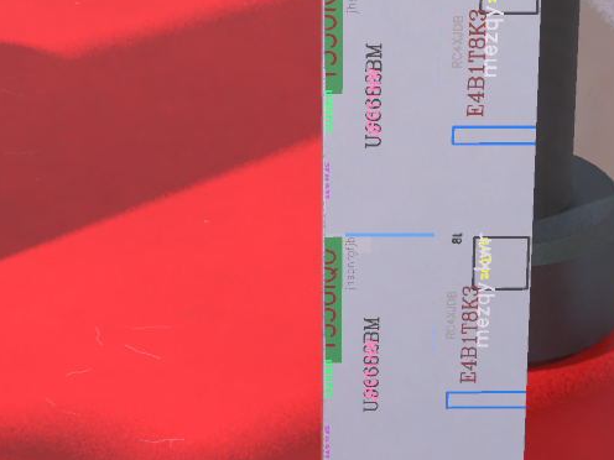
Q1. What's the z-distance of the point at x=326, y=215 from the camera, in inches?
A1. 19 in

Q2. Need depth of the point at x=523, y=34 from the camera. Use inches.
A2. 18.4 in

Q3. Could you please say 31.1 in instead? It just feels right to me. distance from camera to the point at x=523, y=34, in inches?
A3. 18.4 in

